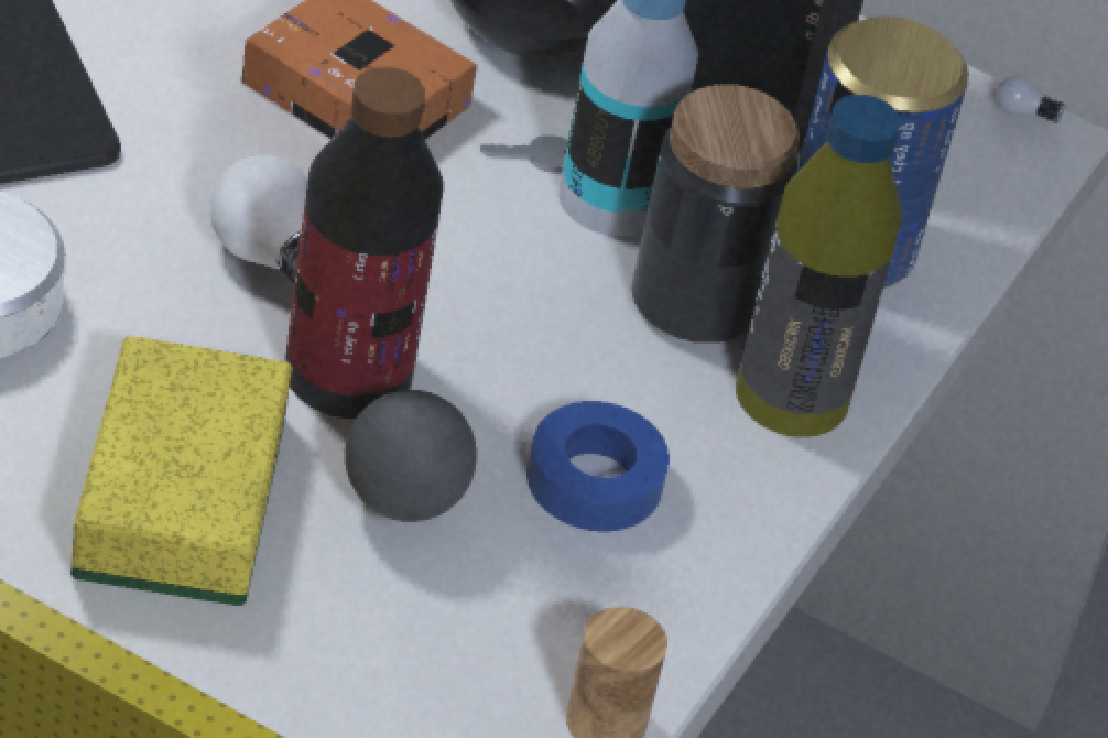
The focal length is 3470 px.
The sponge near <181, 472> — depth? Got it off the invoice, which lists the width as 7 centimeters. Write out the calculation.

Real size ≈ 7.0 cm, as given
Opposite edges: (92, 452), (269, 488)
Apparent size = √((269 − 92)² + (488 − 452)²) = 181 px
Distance from the camera = focal length × real size ÷ apparent size = 3470 × 7.0 ÷ 181 = 134.2 cm
